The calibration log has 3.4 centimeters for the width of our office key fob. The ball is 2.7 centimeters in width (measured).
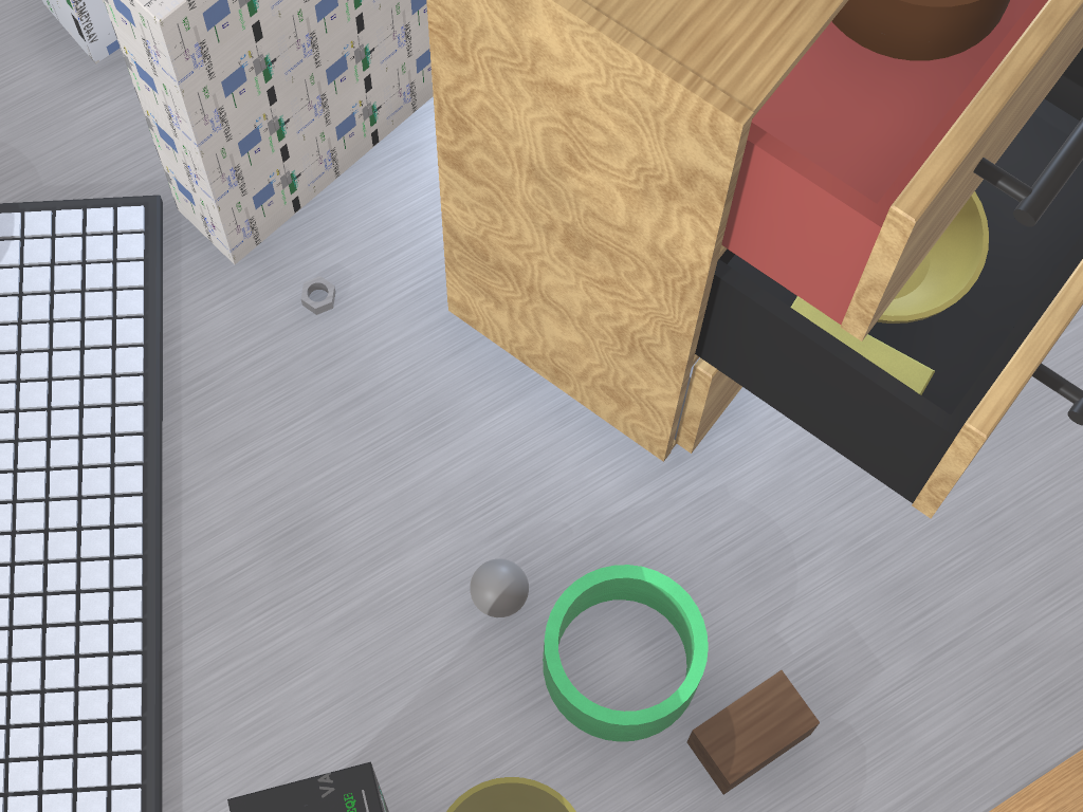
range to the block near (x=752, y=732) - 86.5 centimeters
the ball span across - 2.7 centimeters
